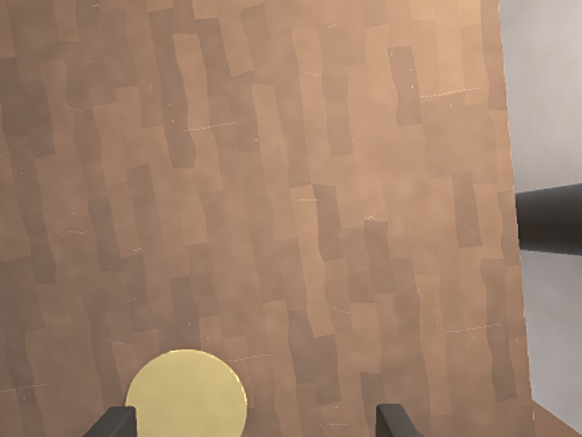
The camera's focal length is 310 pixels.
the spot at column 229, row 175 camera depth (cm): 24.3
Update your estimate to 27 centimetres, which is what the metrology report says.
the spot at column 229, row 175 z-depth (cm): 27
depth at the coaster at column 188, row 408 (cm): 25.8
